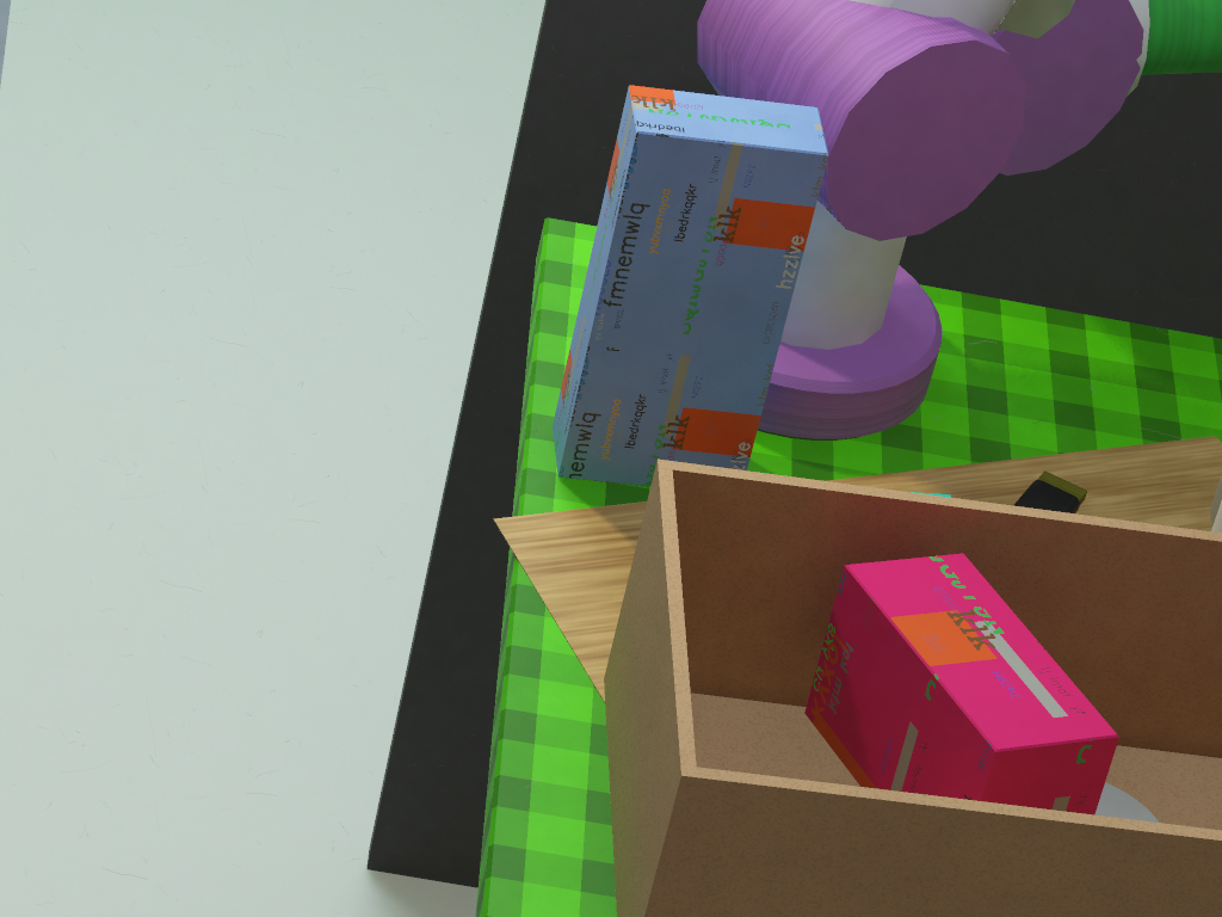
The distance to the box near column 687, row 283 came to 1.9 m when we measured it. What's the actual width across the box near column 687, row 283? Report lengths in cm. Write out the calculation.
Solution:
Depth = 190.0 cm (your figure)
Endpoints: (587, 269), (786, 314)
Size in the image = √((786 − 587)² + (314 − 269)²) = 204 px
Focal length ≈ 4210 px
Actual size = depth × size in the image ÷ focal length = 190.0 × 204 ÷ 4210 = 9.2 cm
